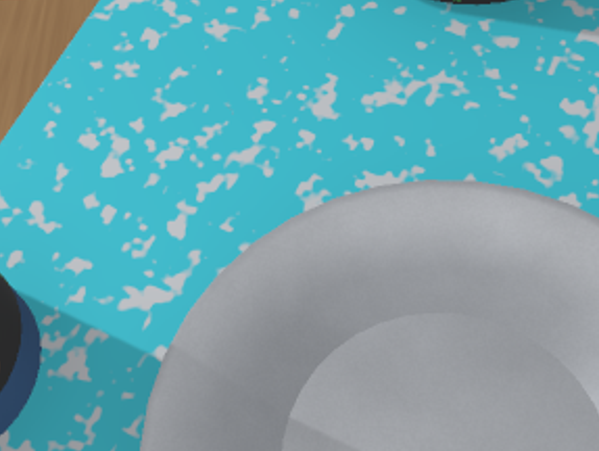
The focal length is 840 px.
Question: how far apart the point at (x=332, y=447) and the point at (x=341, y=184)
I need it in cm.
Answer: I get 8.2 centimetres.

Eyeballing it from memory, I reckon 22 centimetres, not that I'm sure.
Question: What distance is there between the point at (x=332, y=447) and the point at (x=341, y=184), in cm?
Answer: About 8.2 centimetres, straight-line.

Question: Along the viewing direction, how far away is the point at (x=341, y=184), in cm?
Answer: Looks like 25.8 centimetres.

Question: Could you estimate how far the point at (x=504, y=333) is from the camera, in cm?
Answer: Around 22.5 centimetres.

